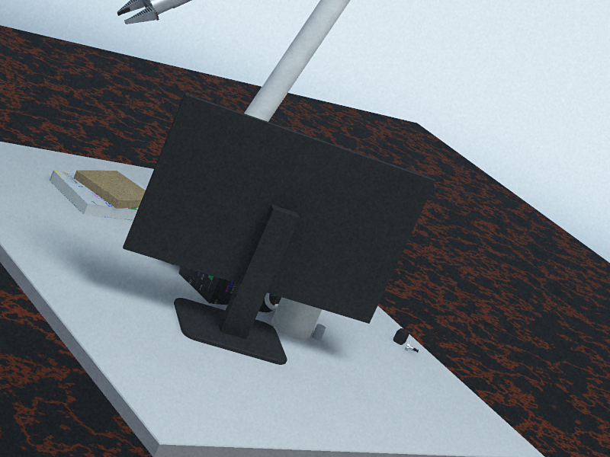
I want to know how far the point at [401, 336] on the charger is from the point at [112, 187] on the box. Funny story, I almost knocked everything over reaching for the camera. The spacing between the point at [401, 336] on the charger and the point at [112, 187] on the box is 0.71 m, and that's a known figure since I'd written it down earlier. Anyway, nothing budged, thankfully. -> 0.71 m
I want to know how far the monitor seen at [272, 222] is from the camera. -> Approx. 2.87 m
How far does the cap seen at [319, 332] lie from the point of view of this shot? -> Approx. 3.12 m
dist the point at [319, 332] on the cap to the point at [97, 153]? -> Approx. 3.59 m
